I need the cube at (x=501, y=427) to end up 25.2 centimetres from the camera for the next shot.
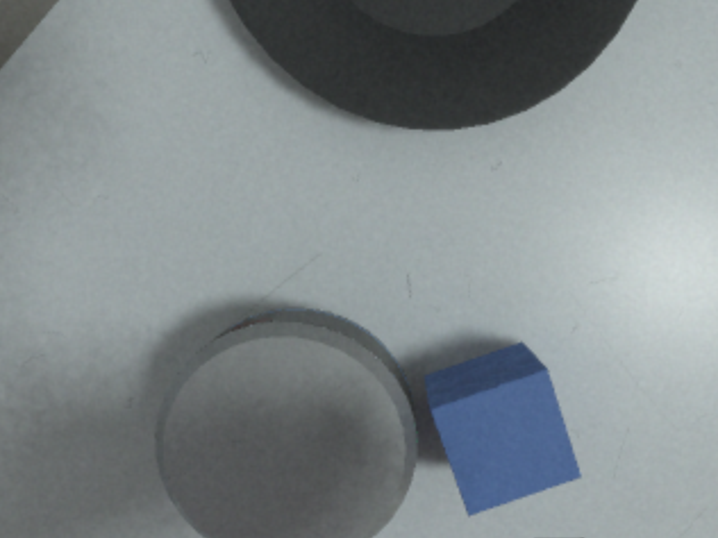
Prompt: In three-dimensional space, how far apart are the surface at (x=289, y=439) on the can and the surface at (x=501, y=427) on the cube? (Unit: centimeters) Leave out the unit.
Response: 6.8

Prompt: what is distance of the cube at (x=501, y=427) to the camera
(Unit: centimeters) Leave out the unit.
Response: 18.8

